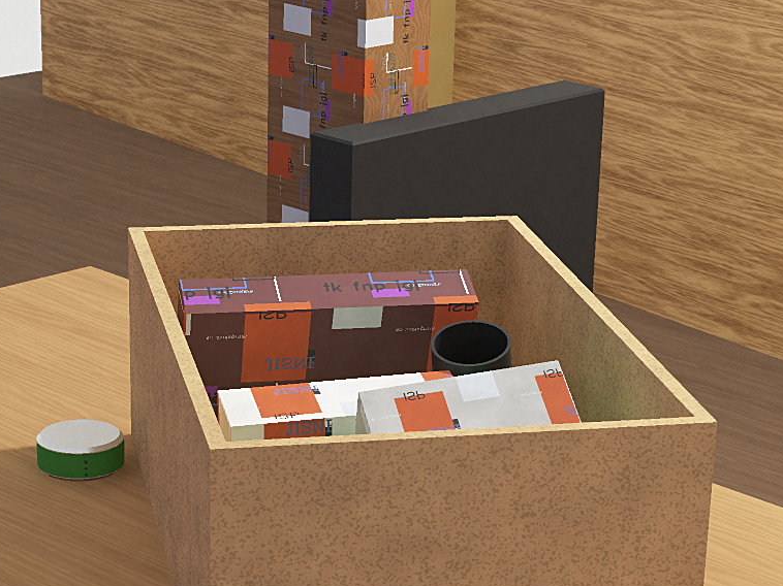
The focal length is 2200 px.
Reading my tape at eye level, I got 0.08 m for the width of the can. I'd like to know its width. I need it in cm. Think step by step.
Real span ≈ 8.0 cm (your figure)
There's nothing to calculate: the width is 8.0 cm.
